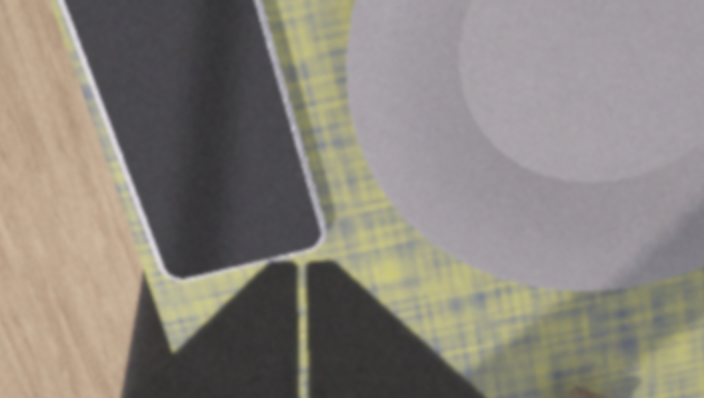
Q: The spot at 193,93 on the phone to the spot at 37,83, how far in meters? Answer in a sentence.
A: They're about 0.851m apart.
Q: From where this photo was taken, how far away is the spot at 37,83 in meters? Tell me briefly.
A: Estimated at 1.157m.
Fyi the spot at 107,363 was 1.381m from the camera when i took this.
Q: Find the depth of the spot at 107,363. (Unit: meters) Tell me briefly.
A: 1.381m, as you mentioned.
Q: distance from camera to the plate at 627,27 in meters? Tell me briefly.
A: 0.388m.
